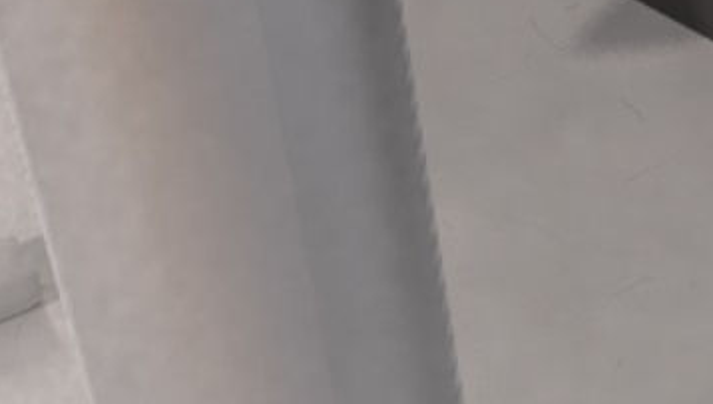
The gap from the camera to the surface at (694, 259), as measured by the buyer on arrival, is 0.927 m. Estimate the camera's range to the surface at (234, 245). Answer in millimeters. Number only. 336
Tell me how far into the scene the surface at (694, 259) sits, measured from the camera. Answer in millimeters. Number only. 927
